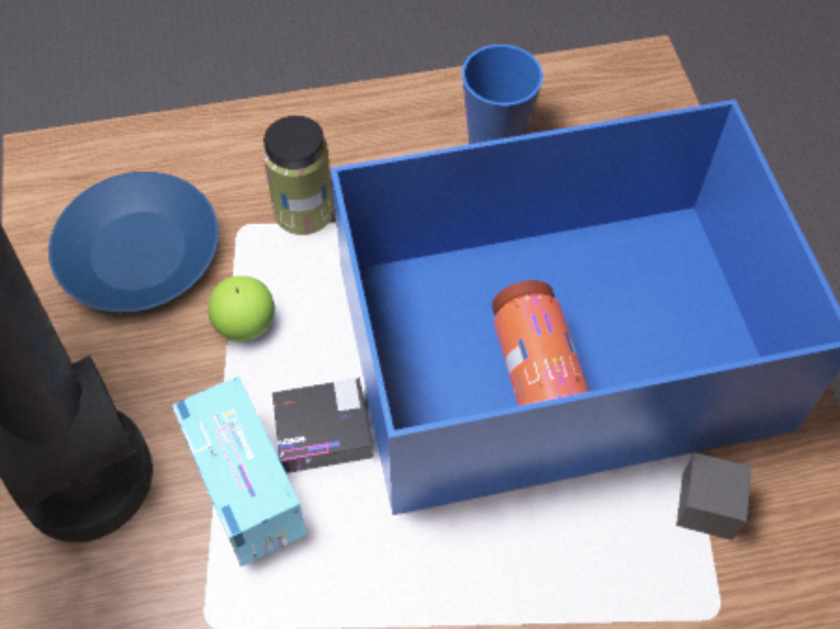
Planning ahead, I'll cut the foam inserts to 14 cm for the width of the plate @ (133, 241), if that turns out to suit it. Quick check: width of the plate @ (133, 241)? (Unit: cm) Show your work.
Distance ≈ 110.9 cm
Opposite edges: (49, 241), (217, 241)
Apparent size = 217 − 49 = 168 px
Focal length ≈ 1110 px
Real size = distance × apparent size ÷ focal length = 110.9 × 168 ÷ 1110 = 16.8 cm
